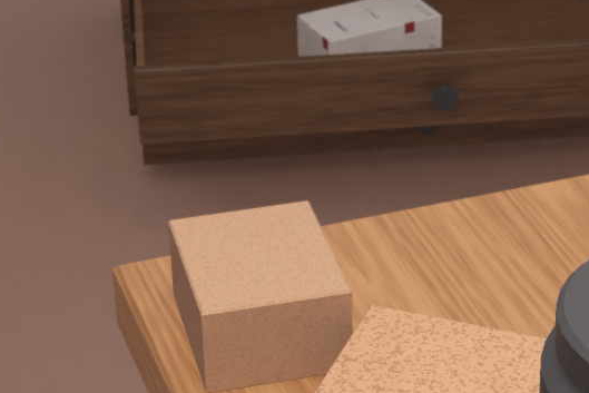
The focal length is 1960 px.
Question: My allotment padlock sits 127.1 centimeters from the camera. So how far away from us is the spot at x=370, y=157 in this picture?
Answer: roughly 221.5 centimeters

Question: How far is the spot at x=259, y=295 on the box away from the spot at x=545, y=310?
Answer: roughly 11.8 centimeters

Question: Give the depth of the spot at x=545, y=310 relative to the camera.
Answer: roughly 73.7 centimeters

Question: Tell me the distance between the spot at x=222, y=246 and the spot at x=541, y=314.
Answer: roughly 12.4 centimeters

